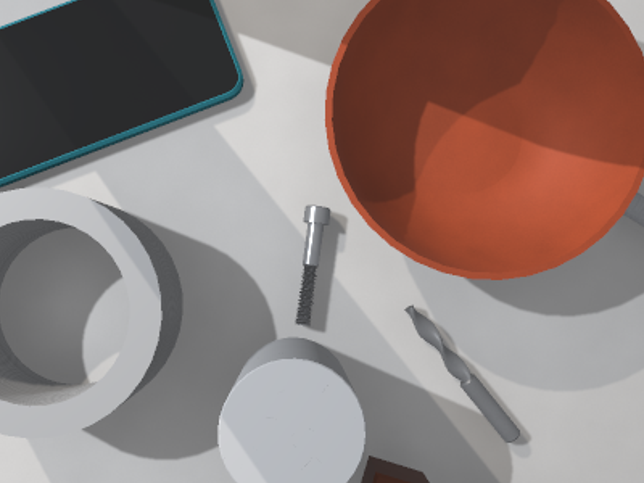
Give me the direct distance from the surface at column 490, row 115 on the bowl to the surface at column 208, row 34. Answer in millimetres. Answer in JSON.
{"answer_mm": 142}
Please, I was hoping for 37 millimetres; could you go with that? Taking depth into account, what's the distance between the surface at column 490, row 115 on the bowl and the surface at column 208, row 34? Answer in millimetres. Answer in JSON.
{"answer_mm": 142}
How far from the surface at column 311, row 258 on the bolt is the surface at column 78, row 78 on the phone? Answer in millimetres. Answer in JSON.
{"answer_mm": 140}
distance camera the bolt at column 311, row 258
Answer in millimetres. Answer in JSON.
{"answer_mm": 292}
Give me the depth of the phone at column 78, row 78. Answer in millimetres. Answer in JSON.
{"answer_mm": 293}
